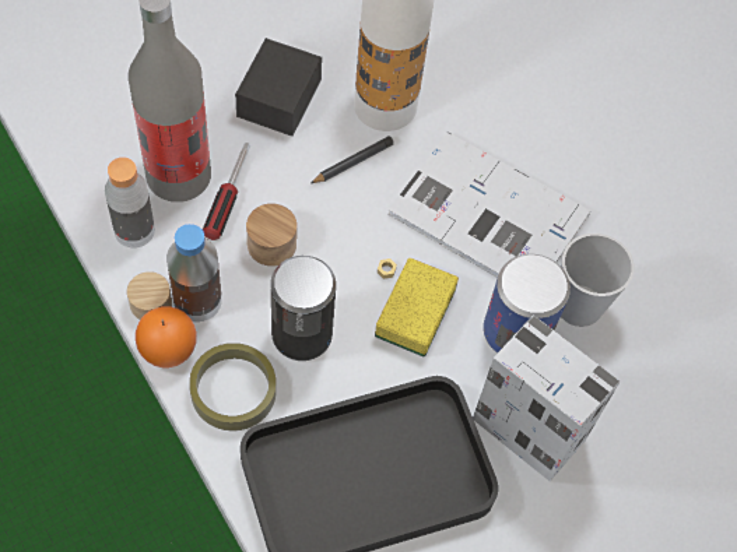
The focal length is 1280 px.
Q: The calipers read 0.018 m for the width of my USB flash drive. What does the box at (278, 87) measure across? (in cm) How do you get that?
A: Depth: about 148.6 cm
Edge pixels: (248, 71), (309, 102)
Size in the image = sqrt((309 - 248)^2 + (102 - 71)^2) = 68 px
Actual size = depth * size in the image / focal length = 148.6 * 68 / 1280 = 7.9 cm
